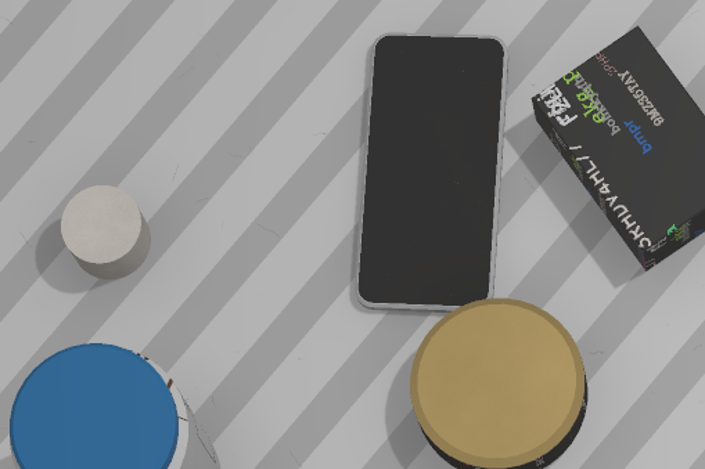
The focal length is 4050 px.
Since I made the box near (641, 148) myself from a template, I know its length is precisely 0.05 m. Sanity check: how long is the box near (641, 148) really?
The longest visible dimension of the box near (641, 148) is 0.05 m.

